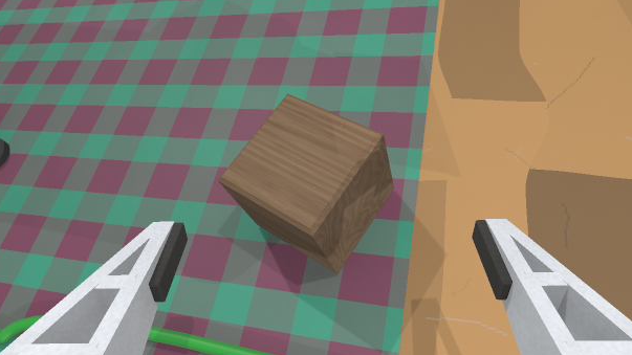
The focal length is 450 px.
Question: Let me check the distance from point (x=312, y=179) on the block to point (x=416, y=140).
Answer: 0.063 m

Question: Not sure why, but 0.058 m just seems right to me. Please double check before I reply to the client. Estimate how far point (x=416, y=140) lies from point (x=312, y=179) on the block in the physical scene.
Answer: 0.063 m

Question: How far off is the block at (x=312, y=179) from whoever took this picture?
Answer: 0.138 m

